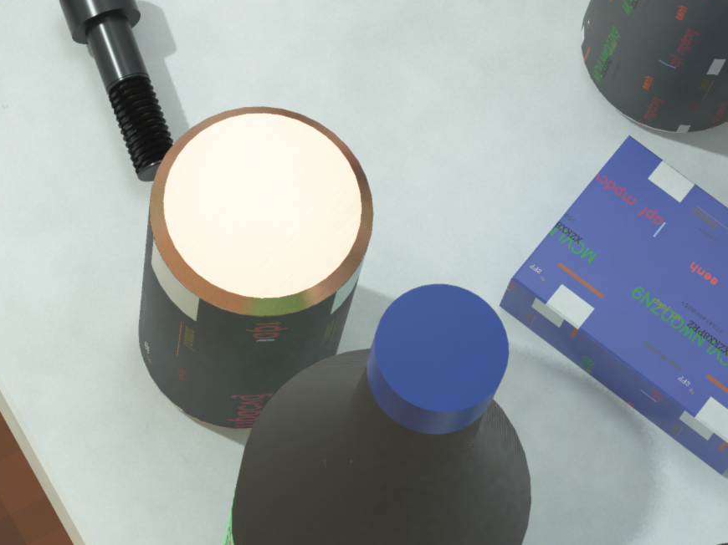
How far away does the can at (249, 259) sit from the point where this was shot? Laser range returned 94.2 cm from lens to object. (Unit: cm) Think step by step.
Depth = 94.2 cm (from the question)
There's nothing to calculate: the depth is 94.2 cm.
